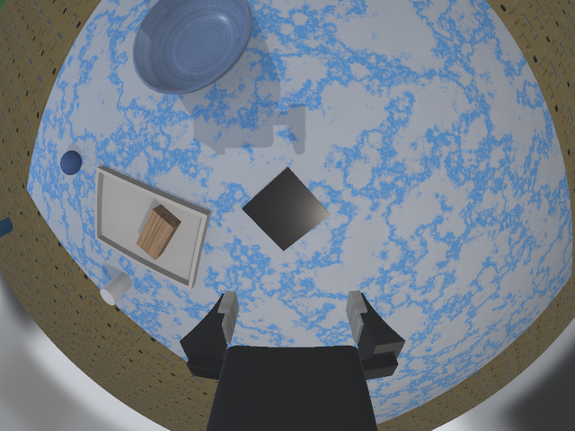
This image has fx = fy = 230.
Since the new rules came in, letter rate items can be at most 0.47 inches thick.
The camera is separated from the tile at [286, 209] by 11 inches.
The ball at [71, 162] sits 9 inches from the camera.
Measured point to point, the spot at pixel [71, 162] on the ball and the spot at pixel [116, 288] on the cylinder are 8 inches apart.
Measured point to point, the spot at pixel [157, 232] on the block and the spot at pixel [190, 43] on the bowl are 9 inches apart.
